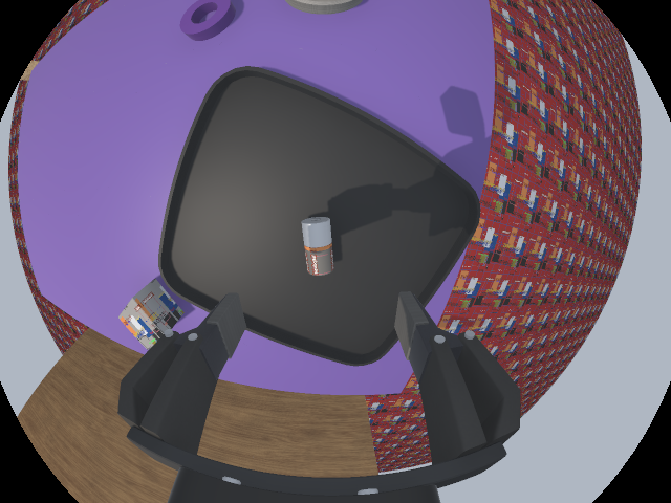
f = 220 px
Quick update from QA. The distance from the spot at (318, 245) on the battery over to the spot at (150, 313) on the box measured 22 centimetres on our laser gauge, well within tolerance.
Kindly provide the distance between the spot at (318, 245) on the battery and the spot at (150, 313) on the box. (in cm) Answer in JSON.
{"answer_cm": 22}

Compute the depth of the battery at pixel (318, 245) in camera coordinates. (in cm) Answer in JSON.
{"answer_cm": 19.4}

